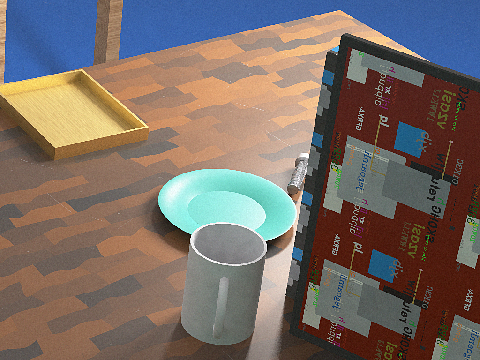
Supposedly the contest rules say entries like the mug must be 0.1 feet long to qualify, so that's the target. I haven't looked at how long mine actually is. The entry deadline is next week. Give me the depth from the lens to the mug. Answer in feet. Roughly 4.5 feet
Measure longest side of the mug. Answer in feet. Roughly 0.4 feet
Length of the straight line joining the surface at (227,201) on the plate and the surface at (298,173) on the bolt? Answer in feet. Roughly 0.4 feet
